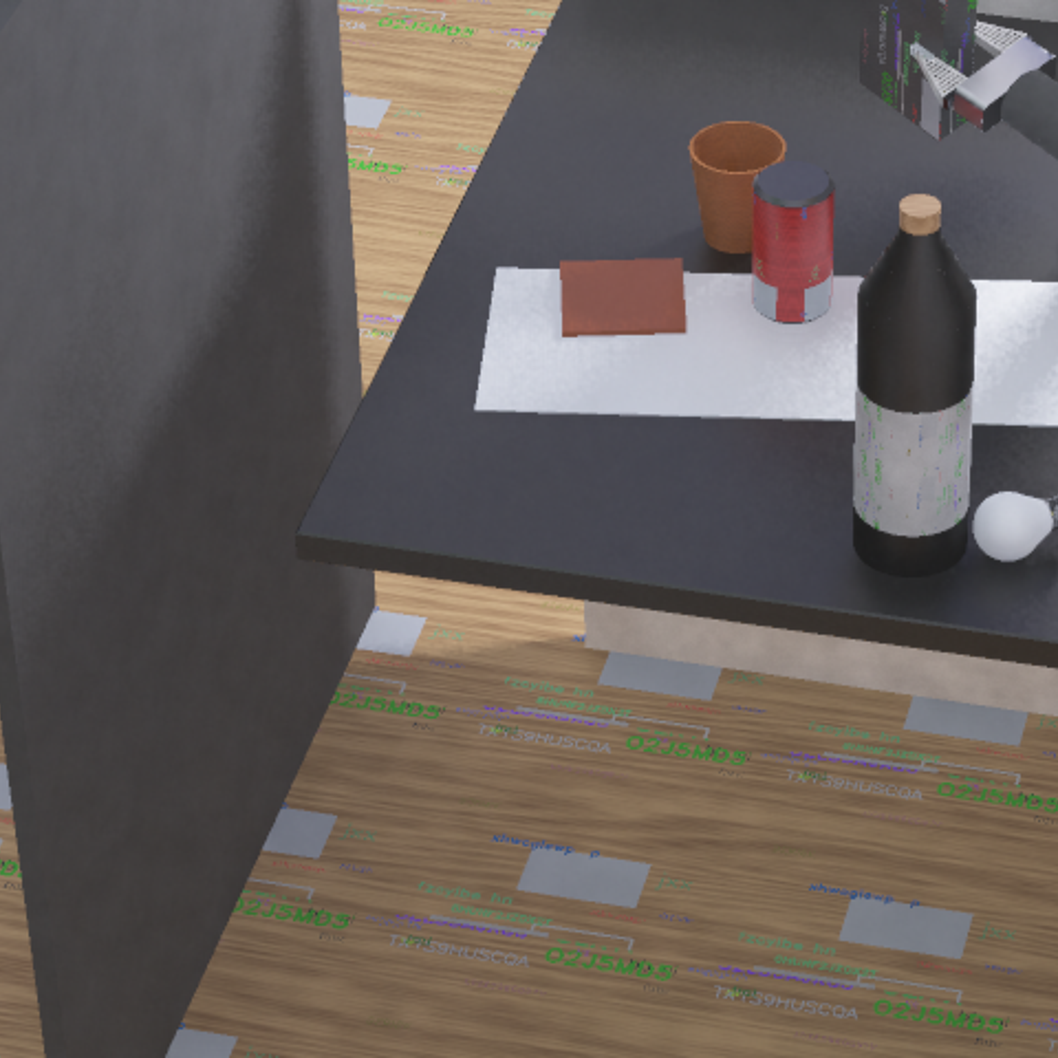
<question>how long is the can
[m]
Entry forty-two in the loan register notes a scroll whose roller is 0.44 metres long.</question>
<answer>0.13 metres</answer>
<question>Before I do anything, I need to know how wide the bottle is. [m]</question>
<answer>0.09 metres</answer>
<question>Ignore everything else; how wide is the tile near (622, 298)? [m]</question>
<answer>0.1 metres</answer>
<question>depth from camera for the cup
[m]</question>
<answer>3.68 metres</answer>
